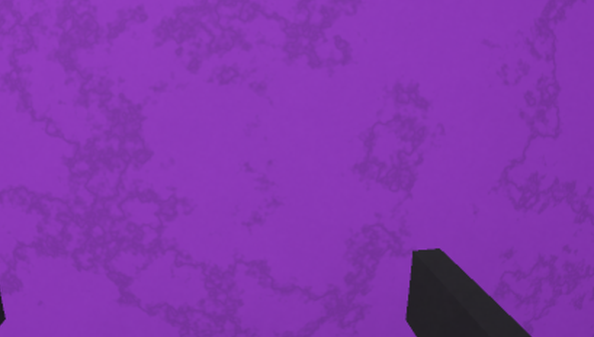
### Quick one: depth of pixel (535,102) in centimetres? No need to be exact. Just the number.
23

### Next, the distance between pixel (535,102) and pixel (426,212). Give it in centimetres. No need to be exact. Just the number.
8

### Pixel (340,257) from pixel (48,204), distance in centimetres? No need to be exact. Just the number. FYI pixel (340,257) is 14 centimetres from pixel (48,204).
14

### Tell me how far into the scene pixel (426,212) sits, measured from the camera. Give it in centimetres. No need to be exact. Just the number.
23

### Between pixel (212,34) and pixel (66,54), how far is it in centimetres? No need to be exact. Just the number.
7

